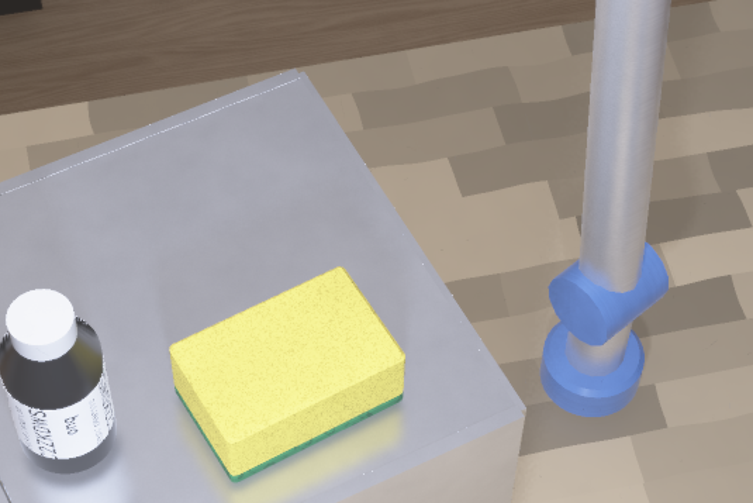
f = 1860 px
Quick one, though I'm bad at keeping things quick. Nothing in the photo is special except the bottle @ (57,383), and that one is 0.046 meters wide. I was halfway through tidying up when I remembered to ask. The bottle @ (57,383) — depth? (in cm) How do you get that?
Physical size ≈ 4.6 cm, as given
Endpoints: (6, 393), (104, 369)
Apparent size = √((104 − 6)² + (393 − 369)²) = 101 px
Depth = focal length × physical size ÷ apparent size = 1860 × 4.6 ÷ 101 = 84.7 cm
